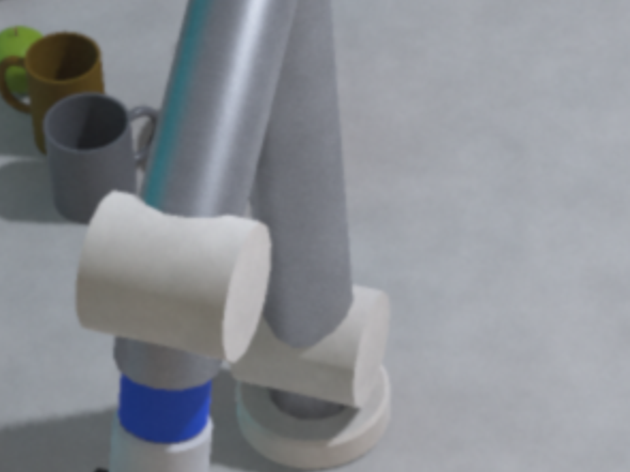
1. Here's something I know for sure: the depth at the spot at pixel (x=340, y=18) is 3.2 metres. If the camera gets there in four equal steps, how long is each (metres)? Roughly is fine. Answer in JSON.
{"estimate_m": 0.8}
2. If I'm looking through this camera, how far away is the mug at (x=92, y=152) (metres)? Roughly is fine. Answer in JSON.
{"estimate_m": 2.9}
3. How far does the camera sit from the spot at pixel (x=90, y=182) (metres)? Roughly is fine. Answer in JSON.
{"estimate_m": 3}
